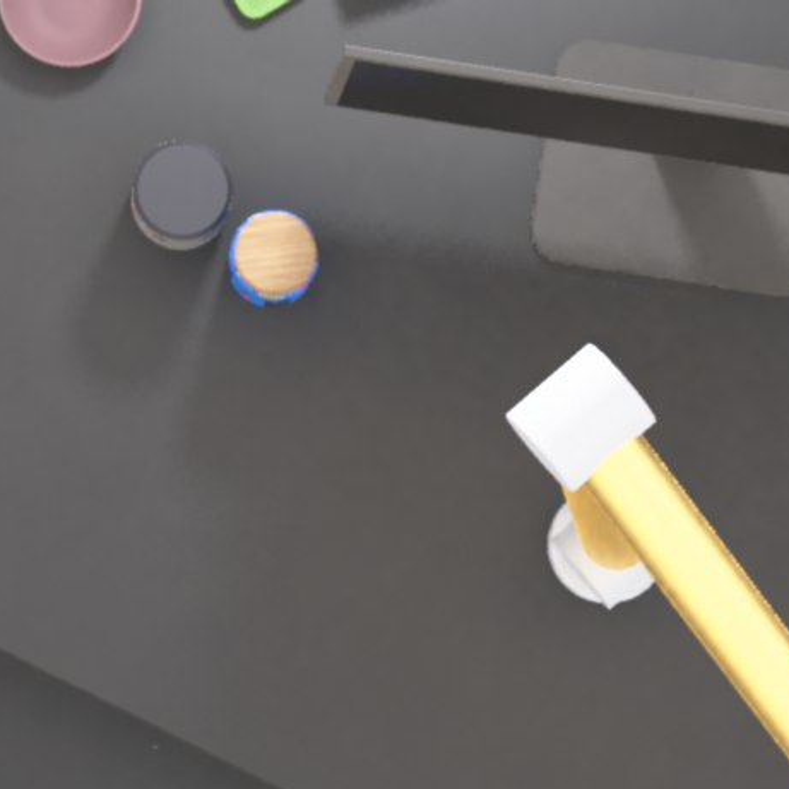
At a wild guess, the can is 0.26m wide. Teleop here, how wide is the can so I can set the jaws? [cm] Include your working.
Depth ≈ 415.7 cm
Edges: (132, 195), (231, 195)
Span in pixels = 231 - 132 = 99 px
Focal length ≈ 5660 px
True span = depth * span in pixels / focal length = 415.7 * 99 / 5660 = 7.3 cm
